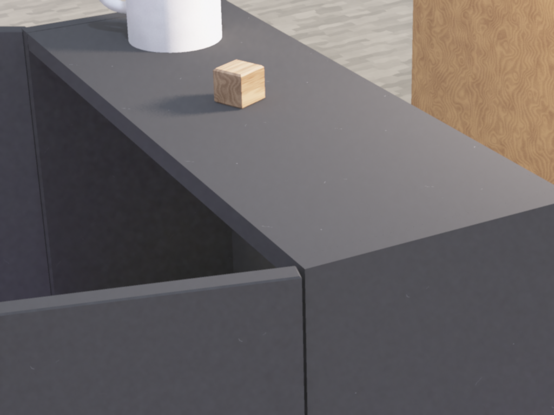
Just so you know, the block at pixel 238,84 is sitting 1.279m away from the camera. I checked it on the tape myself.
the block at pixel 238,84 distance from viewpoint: 1.279m.
